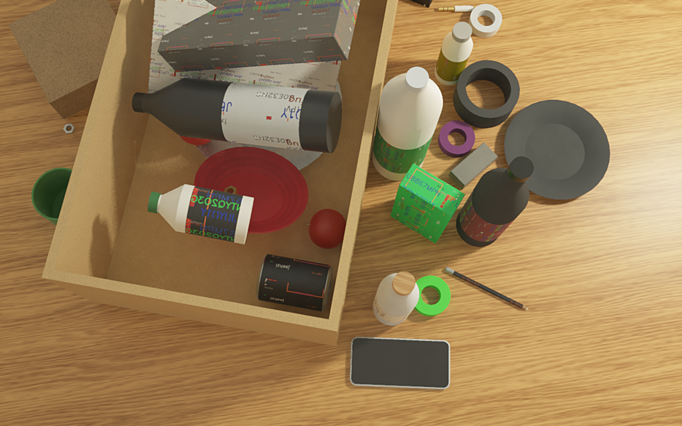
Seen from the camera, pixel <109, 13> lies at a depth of 127.5 cm.
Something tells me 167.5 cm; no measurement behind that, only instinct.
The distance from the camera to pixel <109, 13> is 127.5 cm.
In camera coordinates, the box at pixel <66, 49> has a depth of 125.7 cm.
